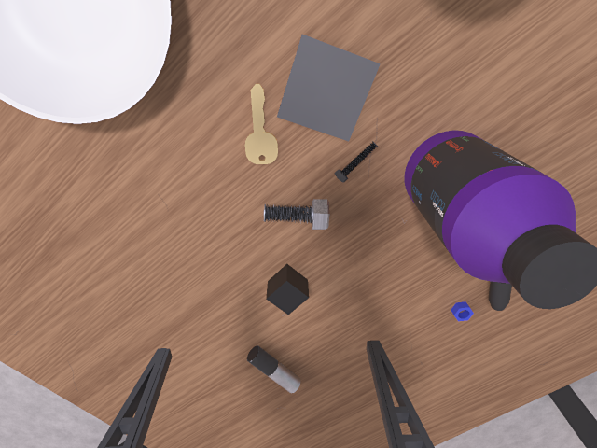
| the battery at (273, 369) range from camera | 11.6 in |
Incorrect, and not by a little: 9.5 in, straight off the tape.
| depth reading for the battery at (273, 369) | 9.5 in |
